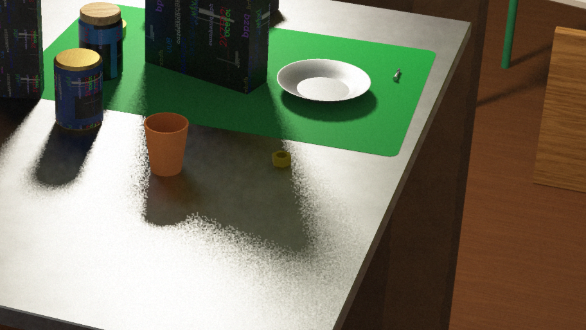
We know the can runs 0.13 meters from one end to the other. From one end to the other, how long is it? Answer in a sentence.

The stated value is 0.13 meters.

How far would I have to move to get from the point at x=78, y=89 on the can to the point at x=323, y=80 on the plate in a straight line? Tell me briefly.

Straight line: 0.45 meters.

